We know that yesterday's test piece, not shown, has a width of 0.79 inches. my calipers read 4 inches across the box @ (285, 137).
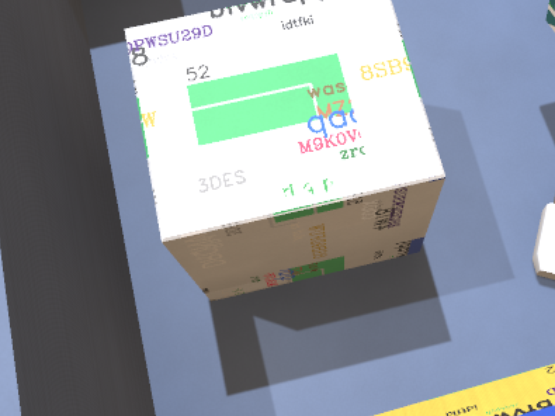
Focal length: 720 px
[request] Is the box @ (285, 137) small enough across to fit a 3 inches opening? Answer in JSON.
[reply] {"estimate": false}
